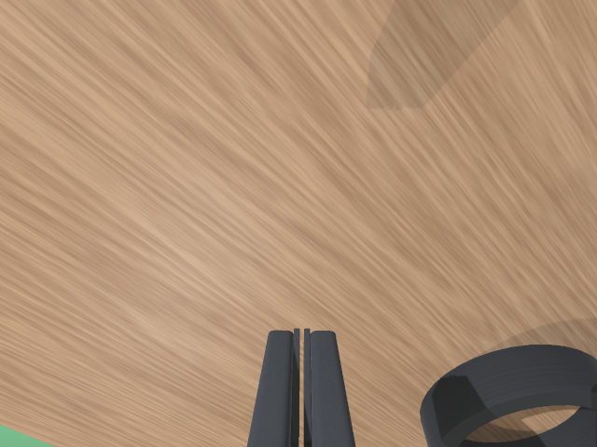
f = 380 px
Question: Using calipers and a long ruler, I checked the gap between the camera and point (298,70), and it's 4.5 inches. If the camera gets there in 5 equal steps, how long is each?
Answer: That comes to 0.9 inches.

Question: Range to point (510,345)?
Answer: The depth is 7.1 inches.

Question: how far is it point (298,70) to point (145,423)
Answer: I get 8.2 inches.

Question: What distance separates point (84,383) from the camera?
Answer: Depth: 7.7 inches.

